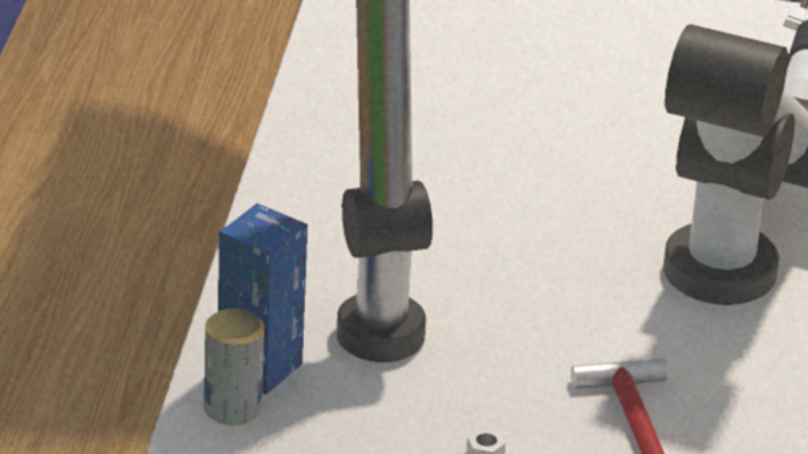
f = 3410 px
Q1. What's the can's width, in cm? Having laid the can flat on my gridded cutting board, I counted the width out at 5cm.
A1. That's given as 5cm.

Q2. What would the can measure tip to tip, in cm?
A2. It's 11cm long.

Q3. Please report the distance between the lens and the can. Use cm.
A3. It's 298cm away.

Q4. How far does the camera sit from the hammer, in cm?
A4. Depth: 303cm.

